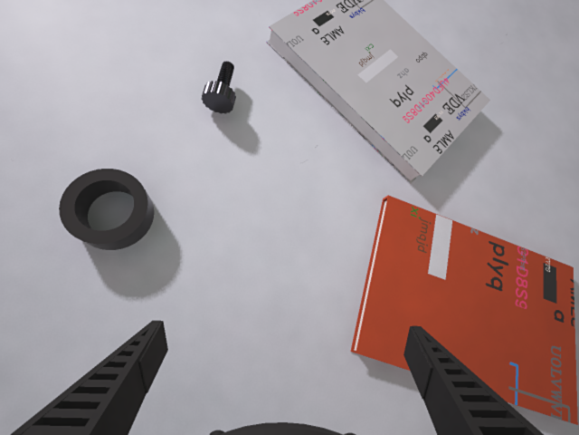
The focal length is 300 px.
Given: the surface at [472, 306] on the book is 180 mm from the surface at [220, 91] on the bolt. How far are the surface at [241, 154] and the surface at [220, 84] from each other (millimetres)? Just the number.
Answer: 38
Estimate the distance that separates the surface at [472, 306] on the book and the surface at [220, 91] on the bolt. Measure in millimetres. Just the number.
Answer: 180
